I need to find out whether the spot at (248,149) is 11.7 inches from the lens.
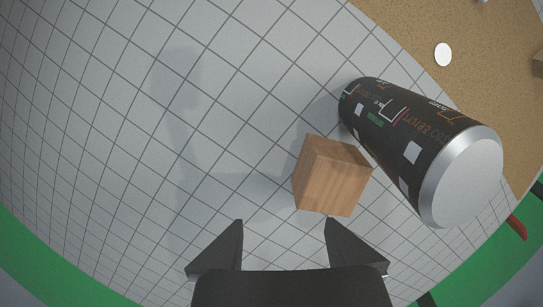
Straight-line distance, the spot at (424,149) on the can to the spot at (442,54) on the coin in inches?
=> 6.4 inches.
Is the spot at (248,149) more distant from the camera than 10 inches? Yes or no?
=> No.
